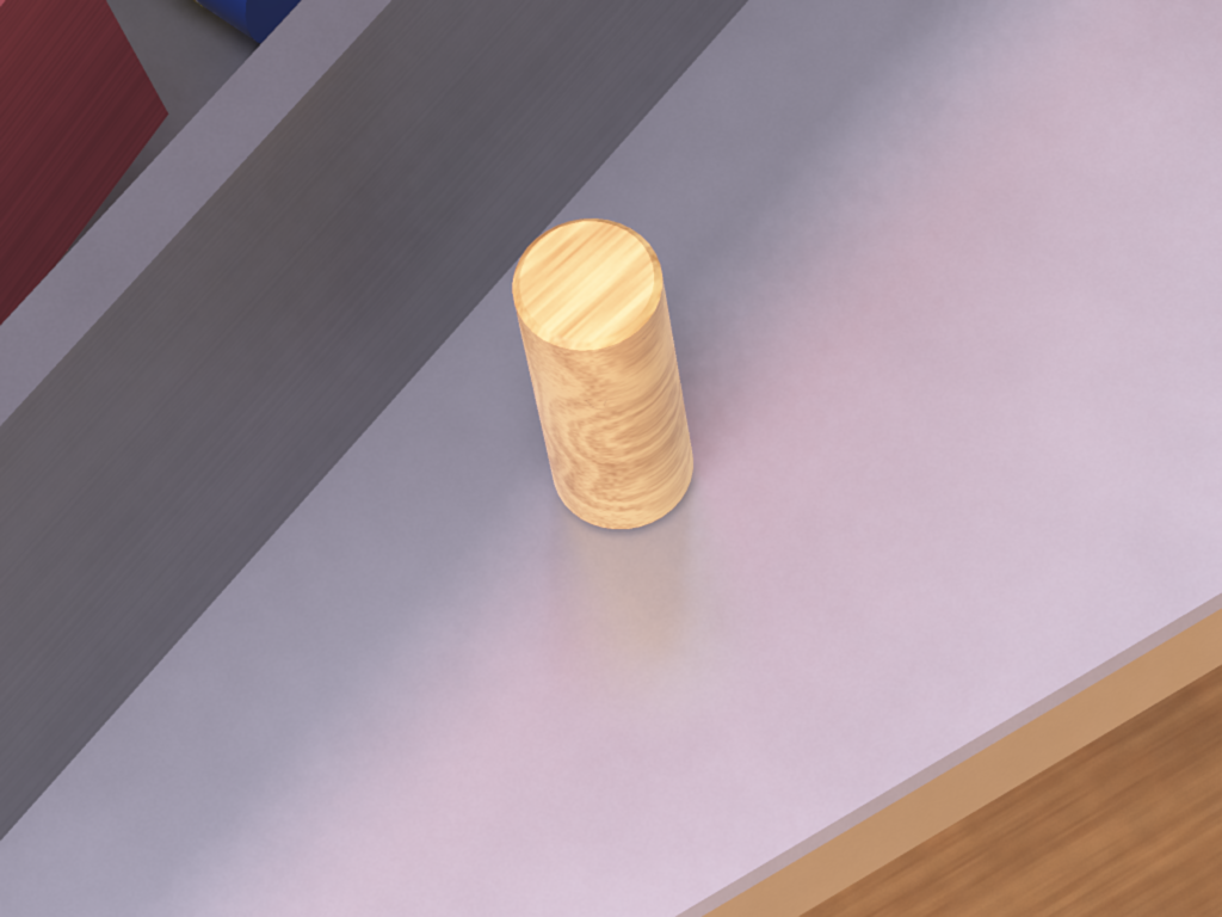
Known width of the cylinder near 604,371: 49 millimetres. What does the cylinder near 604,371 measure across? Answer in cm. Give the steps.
Physical size ≈ 4.9 cm (from the question)
No estimate is needed, so the answer is 4.9 cm.
